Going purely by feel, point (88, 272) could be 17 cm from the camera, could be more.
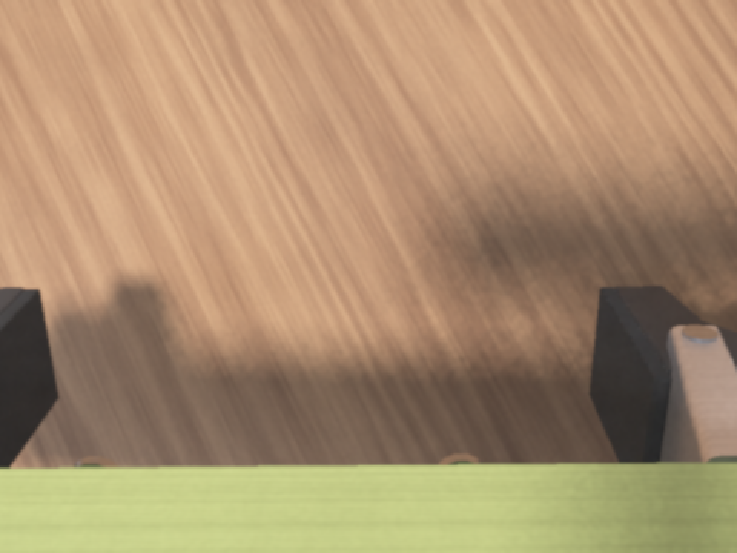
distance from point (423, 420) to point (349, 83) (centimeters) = 7
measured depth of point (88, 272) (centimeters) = 18
